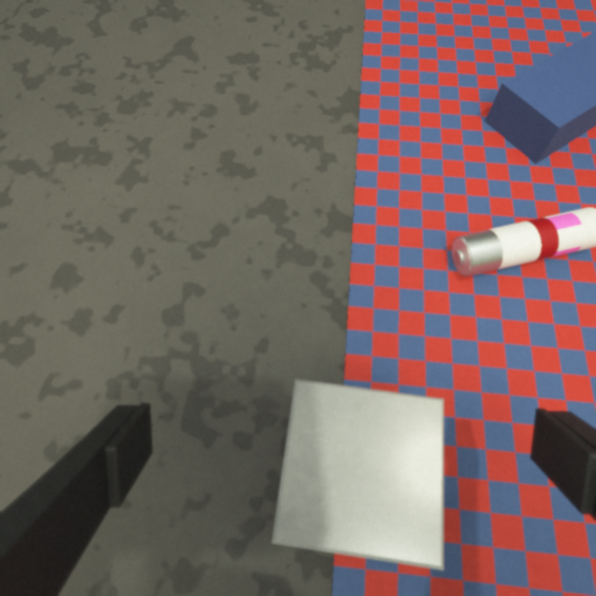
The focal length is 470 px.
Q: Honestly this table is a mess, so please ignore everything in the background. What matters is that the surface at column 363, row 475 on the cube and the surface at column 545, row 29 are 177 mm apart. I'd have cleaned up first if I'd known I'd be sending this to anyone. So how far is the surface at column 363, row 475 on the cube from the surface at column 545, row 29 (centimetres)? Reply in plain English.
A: I'll go with the given 17.7 centimetres.
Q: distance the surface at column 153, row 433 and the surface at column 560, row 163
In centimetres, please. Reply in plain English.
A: 13.9 centimetres
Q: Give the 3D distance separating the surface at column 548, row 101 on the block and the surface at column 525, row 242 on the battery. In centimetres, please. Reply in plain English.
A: 4.7 centimetres
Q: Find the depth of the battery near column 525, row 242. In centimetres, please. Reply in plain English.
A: Depth: 11.8 centimetres.
